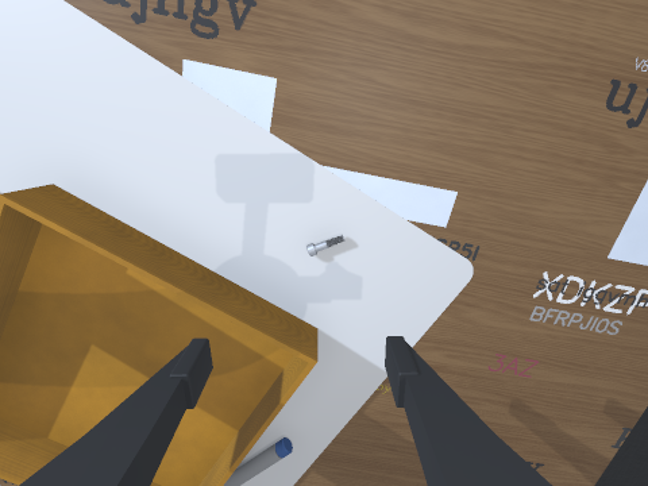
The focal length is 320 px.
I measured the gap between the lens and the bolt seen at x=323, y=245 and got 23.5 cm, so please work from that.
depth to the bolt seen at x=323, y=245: 23.5 cm
